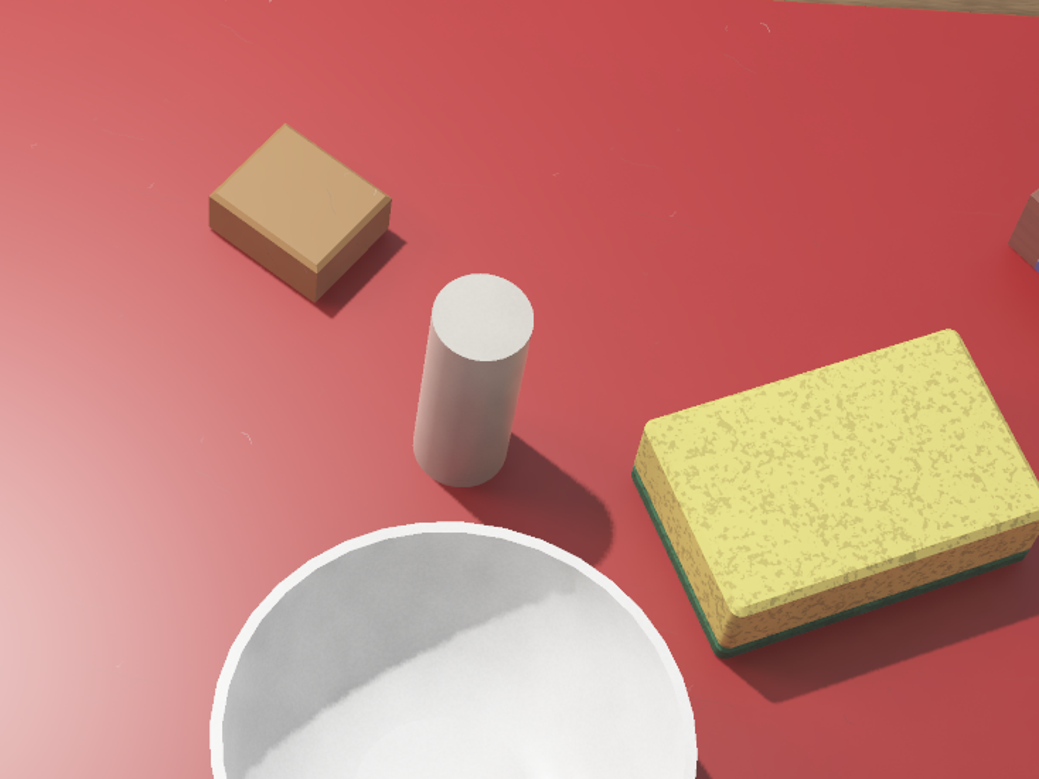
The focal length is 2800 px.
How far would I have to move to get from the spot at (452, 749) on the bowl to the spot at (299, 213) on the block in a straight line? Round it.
Approximately 17cm.

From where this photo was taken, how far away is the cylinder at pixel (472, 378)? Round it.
Approximately 73cm.

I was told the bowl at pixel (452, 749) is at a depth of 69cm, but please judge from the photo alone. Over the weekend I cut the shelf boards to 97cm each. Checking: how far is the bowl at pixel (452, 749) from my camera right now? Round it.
Approximately 74cm.

